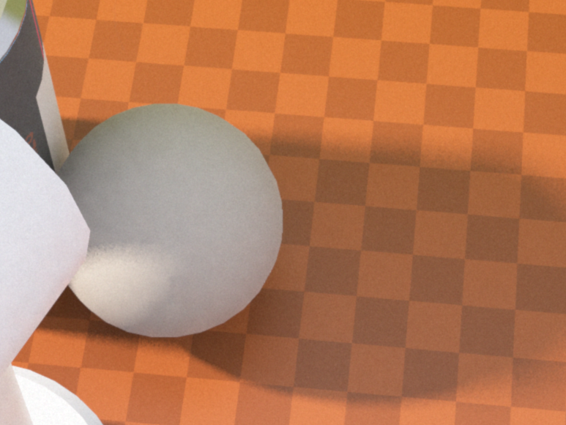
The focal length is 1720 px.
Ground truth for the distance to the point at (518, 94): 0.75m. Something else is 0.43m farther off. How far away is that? 1.18m.
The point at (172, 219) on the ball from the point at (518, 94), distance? ~0.199m.
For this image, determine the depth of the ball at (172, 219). ~0.623m.
